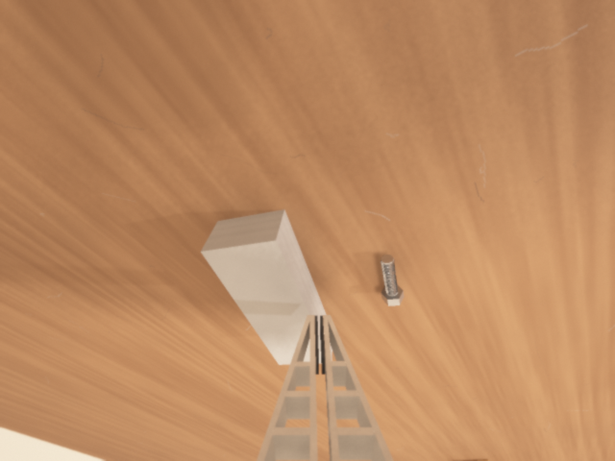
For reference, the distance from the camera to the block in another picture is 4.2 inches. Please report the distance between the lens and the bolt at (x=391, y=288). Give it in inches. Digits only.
5.3
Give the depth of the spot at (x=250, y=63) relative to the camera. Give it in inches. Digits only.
3.4
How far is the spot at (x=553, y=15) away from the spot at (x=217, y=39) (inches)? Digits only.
3.6
